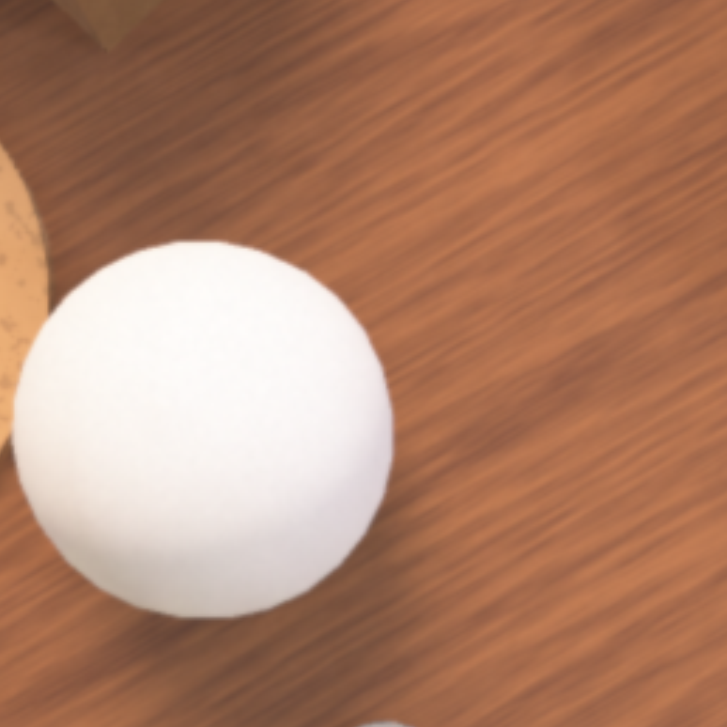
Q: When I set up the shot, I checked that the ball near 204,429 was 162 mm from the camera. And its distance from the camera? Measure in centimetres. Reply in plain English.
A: The ball near 204,429 sits 16.2 centimeters from the camera.
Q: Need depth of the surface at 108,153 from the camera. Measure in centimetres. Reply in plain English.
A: The distance between the lens and the surface at 108,153 is 23.3 centimeters.
